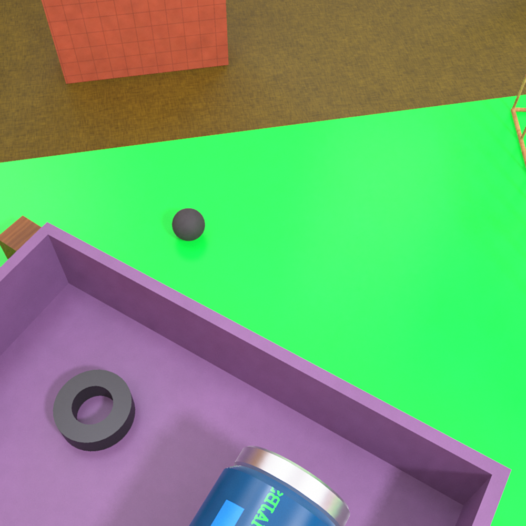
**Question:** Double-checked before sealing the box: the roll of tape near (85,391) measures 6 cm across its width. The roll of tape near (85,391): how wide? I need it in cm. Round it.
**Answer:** 6 cm

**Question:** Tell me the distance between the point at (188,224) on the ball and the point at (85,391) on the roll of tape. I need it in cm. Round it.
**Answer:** Around 18 cm

